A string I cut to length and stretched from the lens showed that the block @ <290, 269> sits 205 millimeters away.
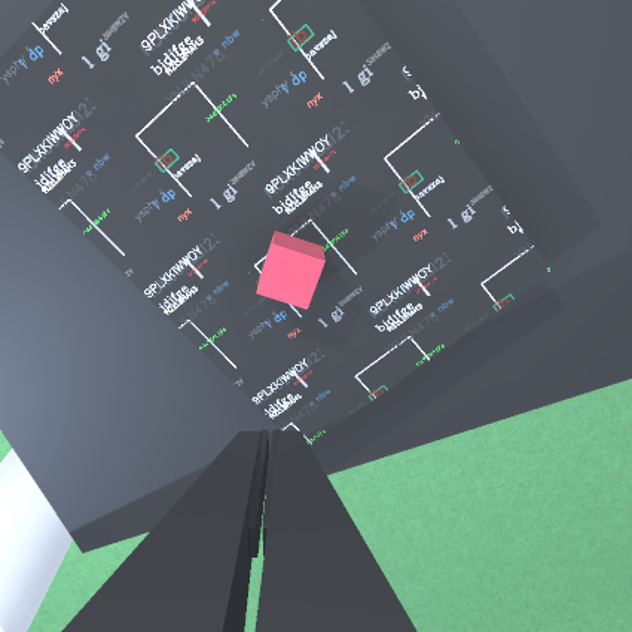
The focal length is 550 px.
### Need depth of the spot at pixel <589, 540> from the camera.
1124 millimeters.

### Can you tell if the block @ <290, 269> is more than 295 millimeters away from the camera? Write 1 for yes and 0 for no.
0

